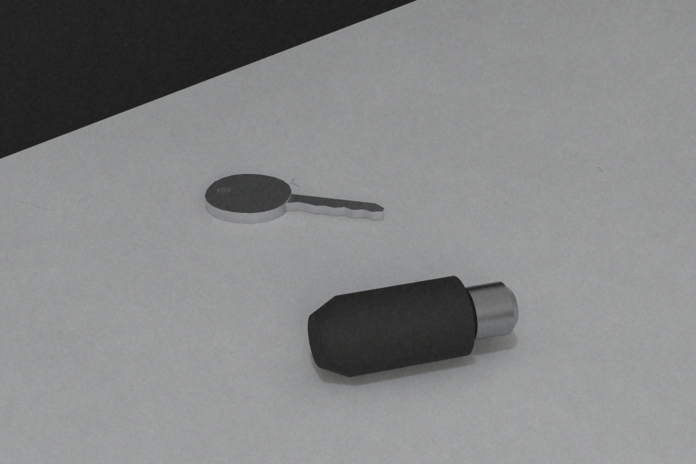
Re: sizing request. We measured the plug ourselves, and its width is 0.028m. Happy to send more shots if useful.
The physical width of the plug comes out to 0.028m.
